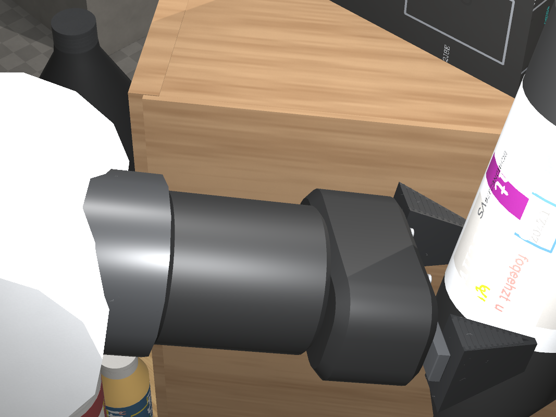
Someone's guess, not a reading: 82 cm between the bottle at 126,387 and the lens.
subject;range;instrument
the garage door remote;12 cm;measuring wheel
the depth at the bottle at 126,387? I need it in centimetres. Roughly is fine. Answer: 95 cm
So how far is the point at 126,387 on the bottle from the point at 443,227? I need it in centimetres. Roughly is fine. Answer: 38 cm
